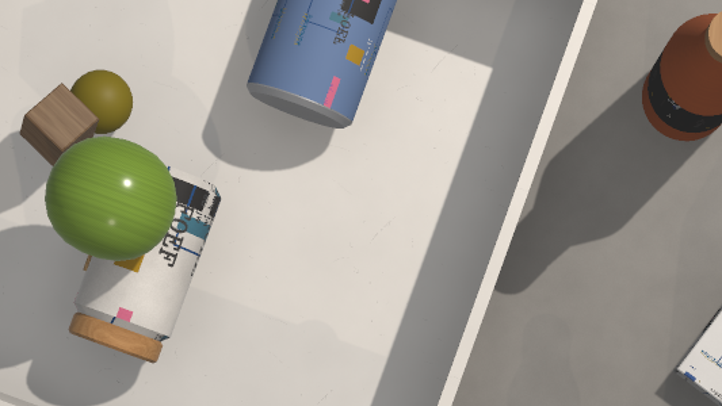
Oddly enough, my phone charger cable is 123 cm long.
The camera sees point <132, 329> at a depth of 144 cm.
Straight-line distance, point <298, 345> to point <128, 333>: 12 cm.
